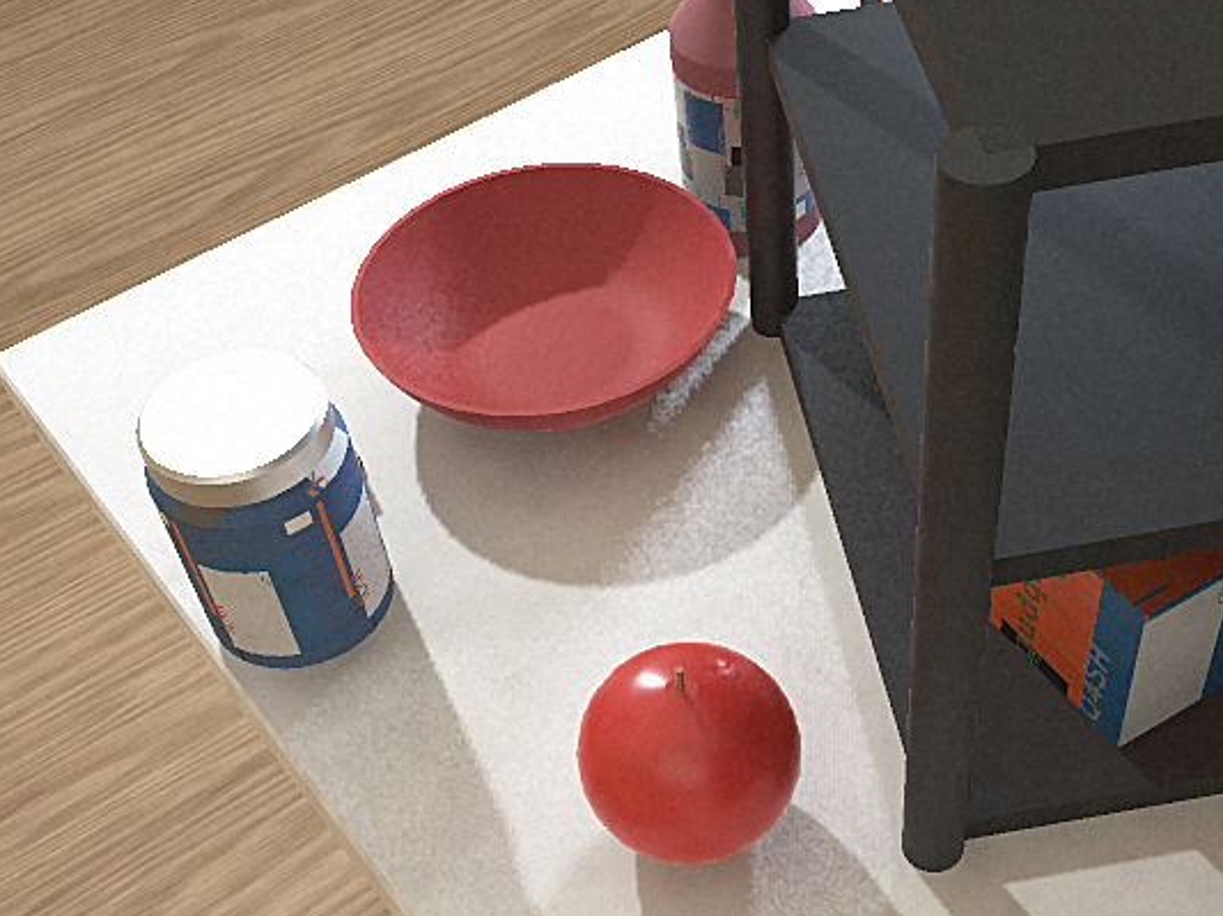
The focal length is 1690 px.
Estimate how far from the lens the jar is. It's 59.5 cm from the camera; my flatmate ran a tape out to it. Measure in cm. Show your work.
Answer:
Distance from the camera = 59.5 cm (given)
So the depth is 59.5 cm.
